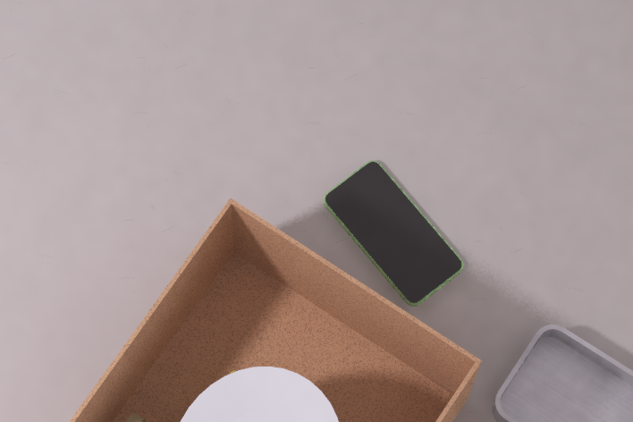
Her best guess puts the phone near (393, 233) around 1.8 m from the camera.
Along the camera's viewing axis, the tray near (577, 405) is 2.3 m out.
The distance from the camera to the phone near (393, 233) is 2.4 m.
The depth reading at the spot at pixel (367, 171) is 2.4 m.
